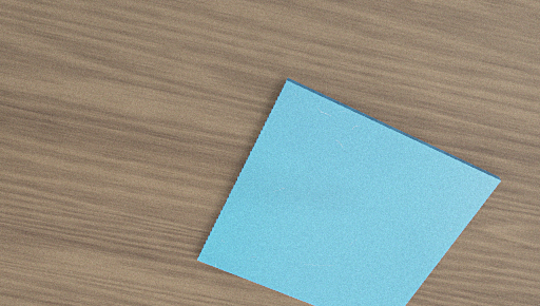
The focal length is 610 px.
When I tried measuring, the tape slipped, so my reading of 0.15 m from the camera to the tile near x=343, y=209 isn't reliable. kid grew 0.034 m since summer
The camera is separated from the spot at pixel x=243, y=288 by 0.225 m.
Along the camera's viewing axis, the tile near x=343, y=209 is 0.201 m out.
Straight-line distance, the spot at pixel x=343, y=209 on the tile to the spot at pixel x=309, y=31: 0.06 m.
